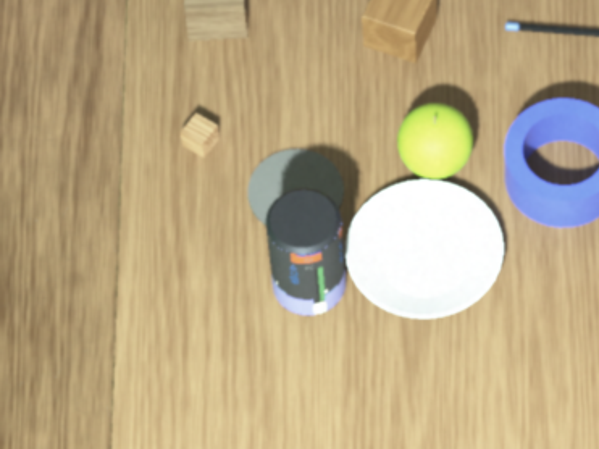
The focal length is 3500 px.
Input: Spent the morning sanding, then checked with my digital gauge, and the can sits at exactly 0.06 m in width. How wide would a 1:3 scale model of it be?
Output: 0.02 m
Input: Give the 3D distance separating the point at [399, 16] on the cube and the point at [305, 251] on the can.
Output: 0.28 m
